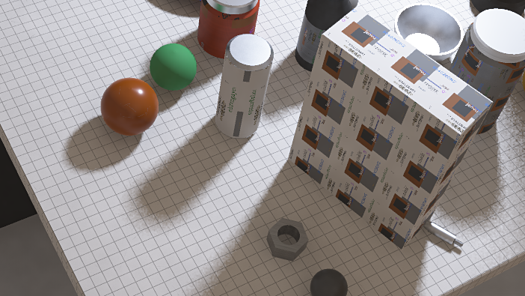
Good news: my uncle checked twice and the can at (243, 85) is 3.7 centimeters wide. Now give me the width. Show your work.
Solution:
Actual span = 3.7 cm (from the question)
There's nothing to calculate: the width is 3.7 cm.
